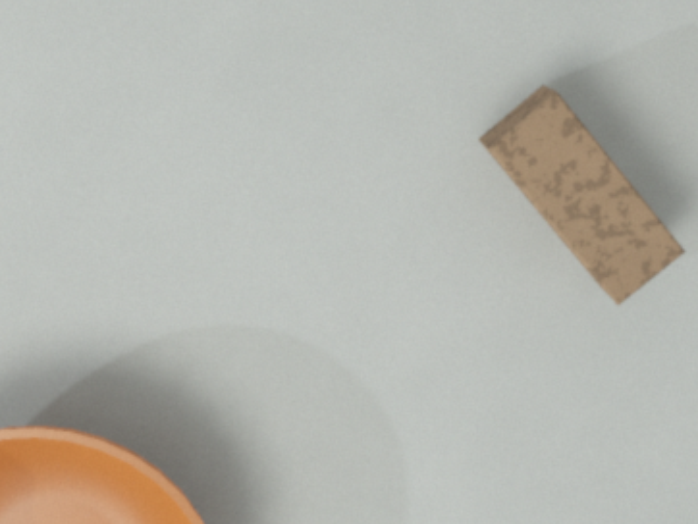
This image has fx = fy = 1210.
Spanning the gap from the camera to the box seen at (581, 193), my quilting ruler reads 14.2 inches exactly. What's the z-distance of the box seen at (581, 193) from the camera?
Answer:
14.2 inches
